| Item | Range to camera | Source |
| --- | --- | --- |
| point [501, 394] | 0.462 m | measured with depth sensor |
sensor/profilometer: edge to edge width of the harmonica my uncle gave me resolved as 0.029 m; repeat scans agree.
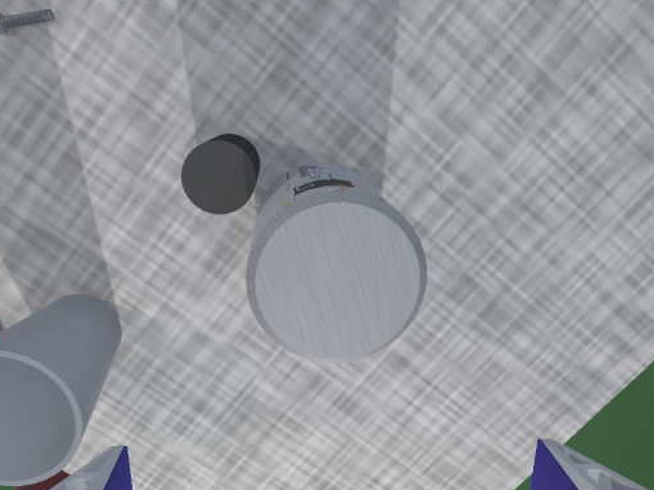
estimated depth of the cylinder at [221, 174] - 0.314 m
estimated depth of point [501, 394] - 0.462 m
